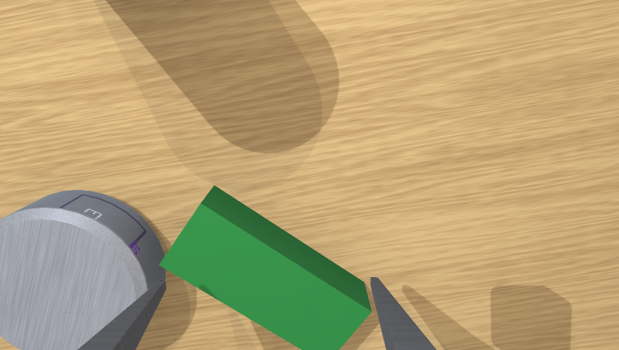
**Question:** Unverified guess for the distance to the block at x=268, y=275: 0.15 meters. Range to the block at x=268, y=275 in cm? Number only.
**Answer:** 19.7

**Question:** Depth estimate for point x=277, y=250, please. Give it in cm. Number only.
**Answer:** 19.5

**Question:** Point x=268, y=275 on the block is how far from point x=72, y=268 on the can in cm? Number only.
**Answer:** 9.1

